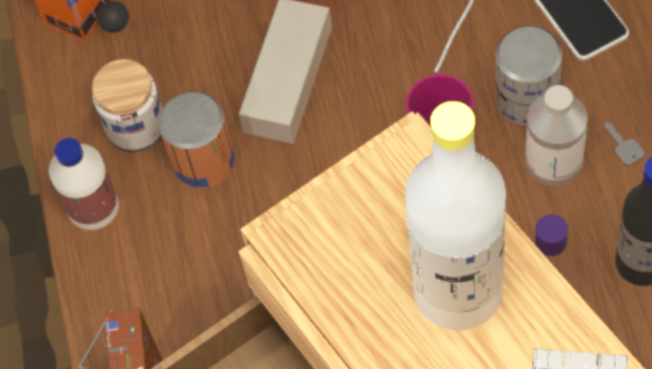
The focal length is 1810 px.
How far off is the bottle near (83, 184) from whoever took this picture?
6.6 ft
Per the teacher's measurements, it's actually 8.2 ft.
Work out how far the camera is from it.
8.2 ft
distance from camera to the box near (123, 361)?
7.5 ft
